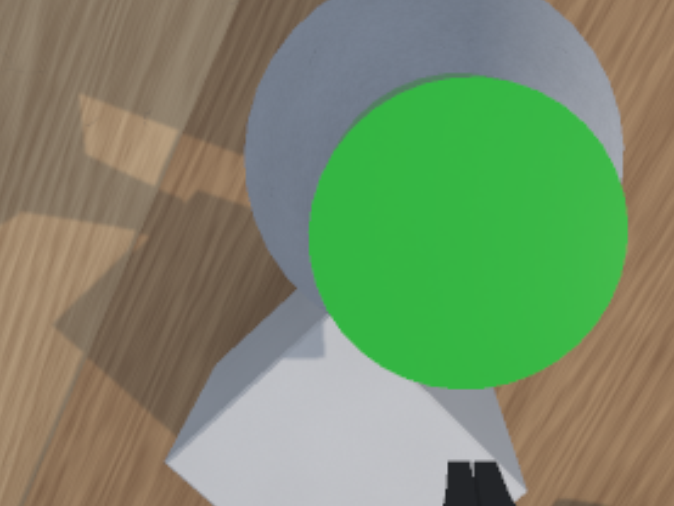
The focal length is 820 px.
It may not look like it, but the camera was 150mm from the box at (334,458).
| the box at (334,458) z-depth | 150mm |
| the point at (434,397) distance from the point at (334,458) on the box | 21mm |
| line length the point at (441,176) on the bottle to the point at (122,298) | 152mm |
